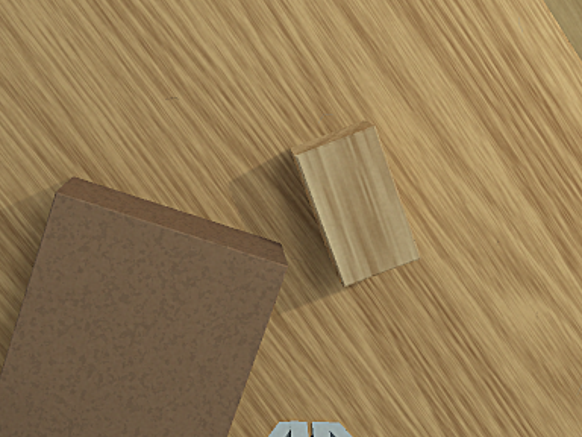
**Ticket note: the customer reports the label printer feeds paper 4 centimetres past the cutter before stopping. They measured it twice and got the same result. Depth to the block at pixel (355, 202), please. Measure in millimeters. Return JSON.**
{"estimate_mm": 398}

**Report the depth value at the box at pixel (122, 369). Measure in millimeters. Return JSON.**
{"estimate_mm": 390}

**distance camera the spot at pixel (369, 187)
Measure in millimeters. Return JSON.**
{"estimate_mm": 397}

